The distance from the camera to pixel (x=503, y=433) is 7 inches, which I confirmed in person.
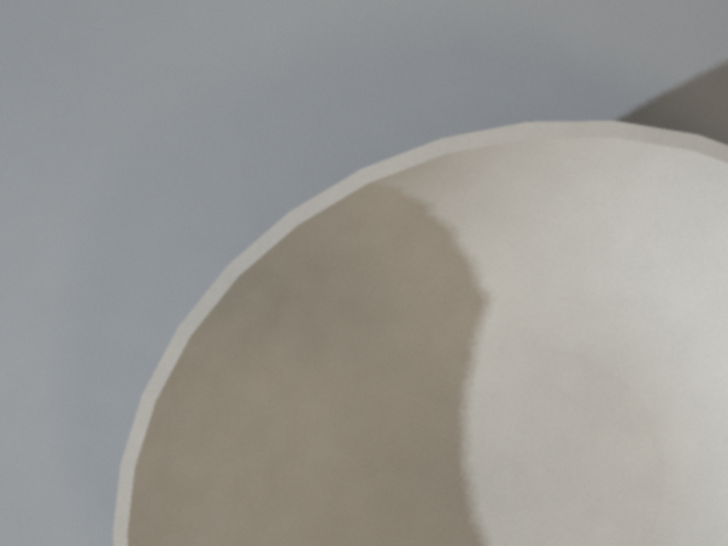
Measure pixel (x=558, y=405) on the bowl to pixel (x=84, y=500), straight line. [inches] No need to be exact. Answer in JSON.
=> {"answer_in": 5}
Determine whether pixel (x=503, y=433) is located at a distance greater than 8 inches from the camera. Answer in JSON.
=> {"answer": false}
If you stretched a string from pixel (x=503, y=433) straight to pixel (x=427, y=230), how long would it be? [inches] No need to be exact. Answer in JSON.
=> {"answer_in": 2}
